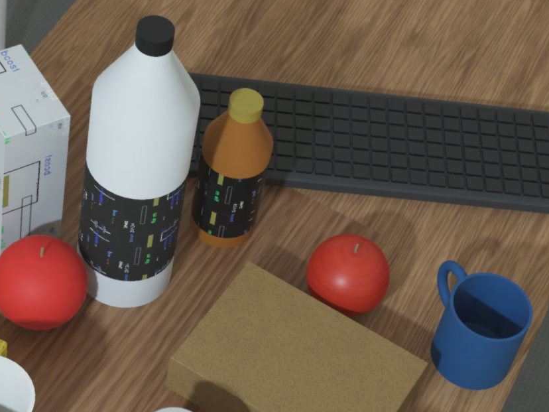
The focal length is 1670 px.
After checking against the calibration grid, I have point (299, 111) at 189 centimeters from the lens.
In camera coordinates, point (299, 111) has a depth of 189 centimeters.
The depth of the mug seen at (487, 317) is 174 centimeters.
